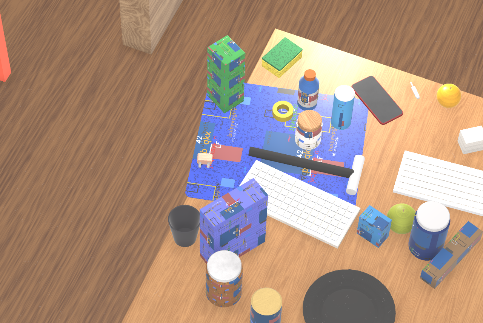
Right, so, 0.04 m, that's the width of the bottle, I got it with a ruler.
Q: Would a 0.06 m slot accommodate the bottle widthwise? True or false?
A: true
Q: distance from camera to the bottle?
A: 2.87 m
